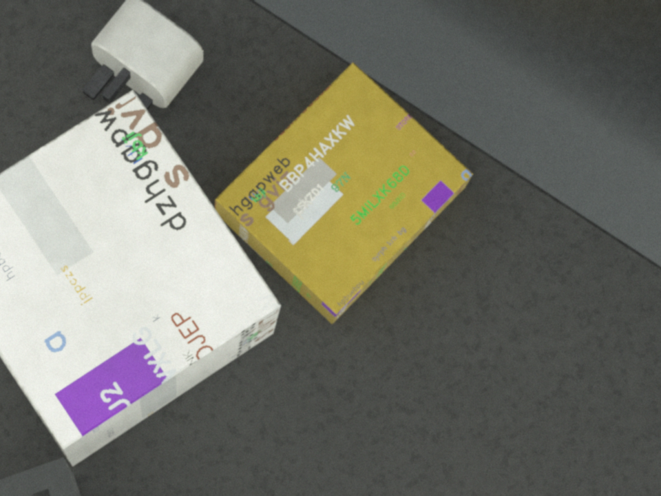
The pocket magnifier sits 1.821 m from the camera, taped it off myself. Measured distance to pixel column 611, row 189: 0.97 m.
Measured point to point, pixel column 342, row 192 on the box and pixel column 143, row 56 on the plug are 0.106 m apart.
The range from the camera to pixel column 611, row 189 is 0.97 m.
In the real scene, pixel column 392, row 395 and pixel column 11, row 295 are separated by 0.181 m, point to point.
